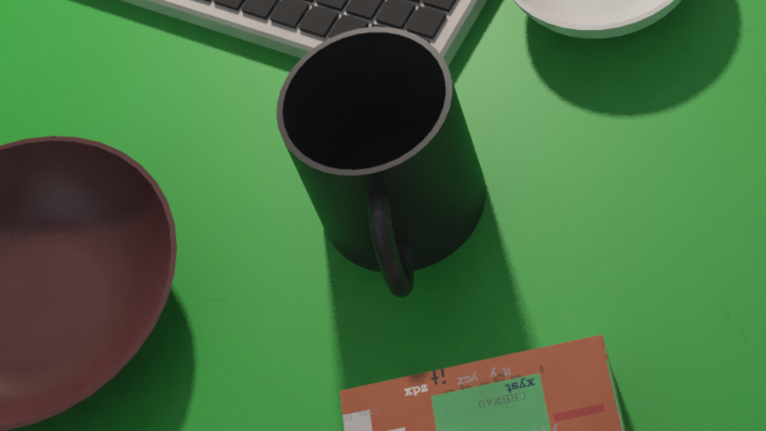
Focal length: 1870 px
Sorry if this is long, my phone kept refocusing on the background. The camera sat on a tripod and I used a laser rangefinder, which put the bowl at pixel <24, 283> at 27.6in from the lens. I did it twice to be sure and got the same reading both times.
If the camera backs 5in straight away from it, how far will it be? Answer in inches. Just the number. 32.6
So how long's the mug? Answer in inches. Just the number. 3.5
